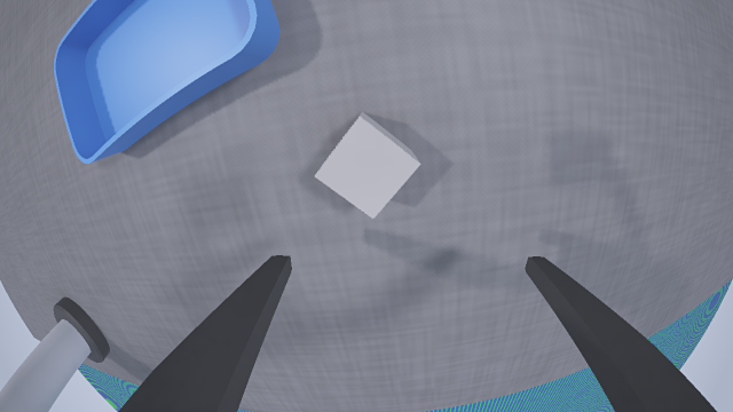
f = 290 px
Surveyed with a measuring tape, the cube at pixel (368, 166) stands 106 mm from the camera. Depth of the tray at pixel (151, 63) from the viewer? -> 112 mm.
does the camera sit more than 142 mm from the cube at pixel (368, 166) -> No.
